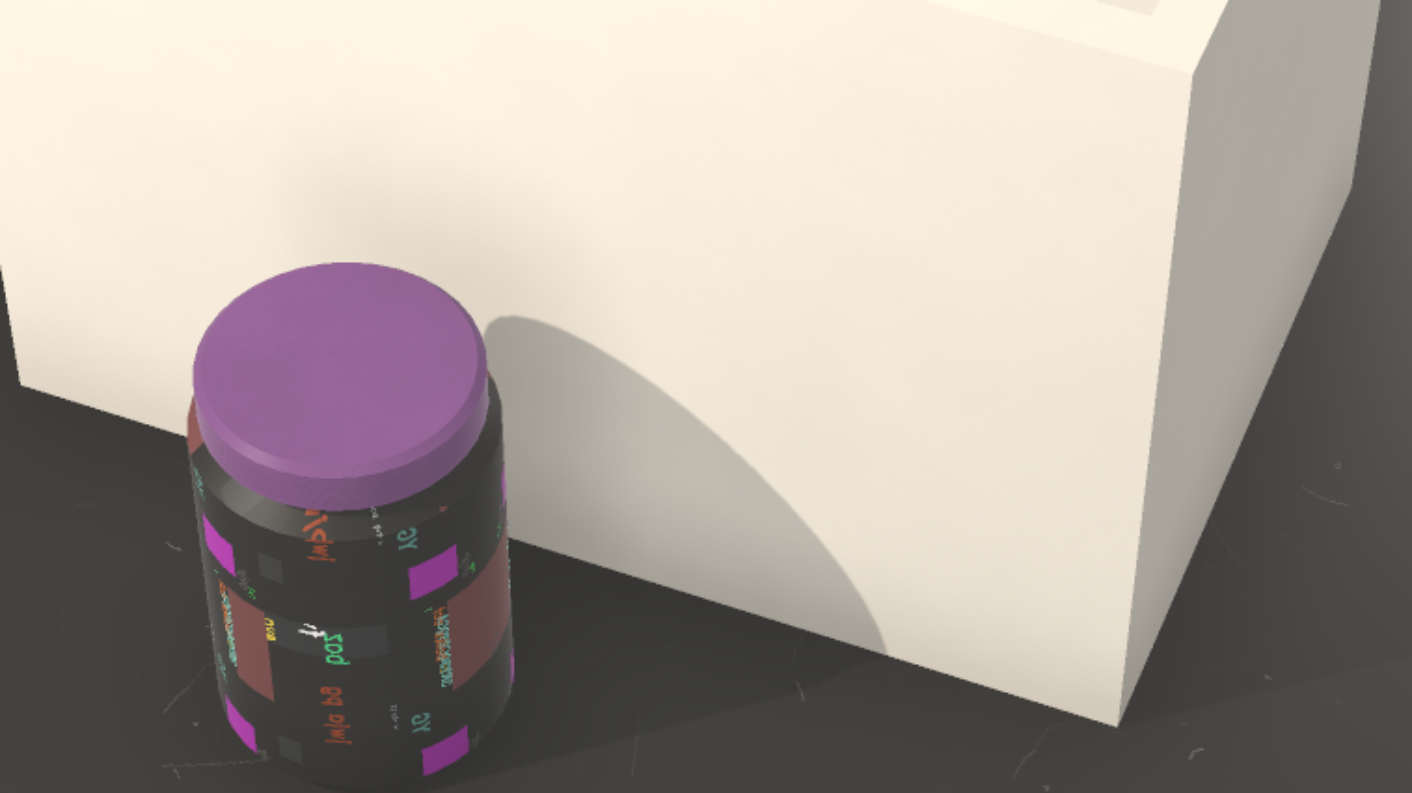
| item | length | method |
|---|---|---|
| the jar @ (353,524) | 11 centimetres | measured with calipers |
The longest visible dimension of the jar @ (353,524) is 11 centimetres.
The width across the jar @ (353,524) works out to 6 centimetres.
